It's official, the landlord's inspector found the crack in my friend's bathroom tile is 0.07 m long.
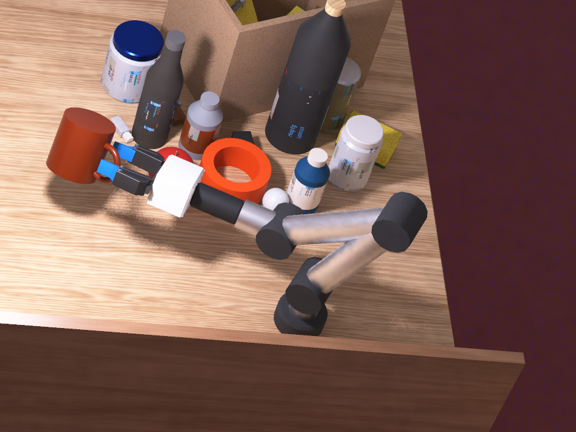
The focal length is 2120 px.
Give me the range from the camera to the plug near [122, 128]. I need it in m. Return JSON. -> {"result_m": 3.44}
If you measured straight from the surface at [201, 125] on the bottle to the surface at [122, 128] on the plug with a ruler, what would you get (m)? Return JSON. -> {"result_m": 0.14}
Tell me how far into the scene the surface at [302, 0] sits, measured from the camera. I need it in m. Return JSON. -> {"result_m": 3.7}
